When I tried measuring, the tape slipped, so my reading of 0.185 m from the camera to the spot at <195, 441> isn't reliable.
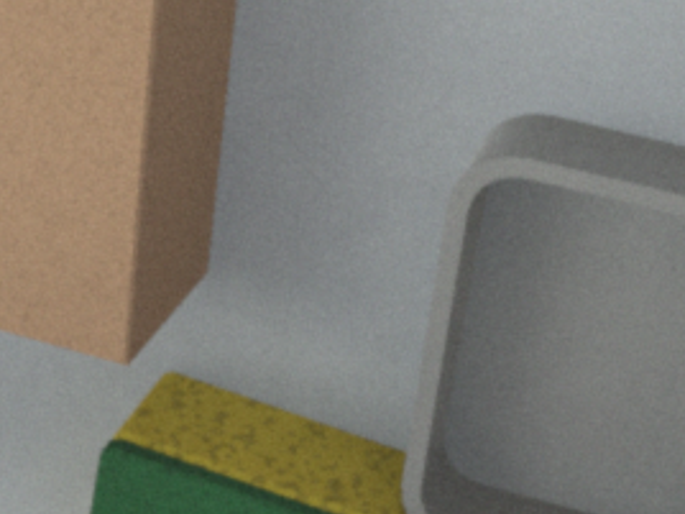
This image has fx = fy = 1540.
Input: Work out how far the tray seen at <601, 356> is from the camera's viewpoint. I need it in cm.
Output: 36.5
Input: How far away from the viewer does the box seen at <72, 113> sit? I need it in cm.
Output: 32.7
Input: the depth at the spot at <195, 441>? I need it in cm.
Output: 38.5
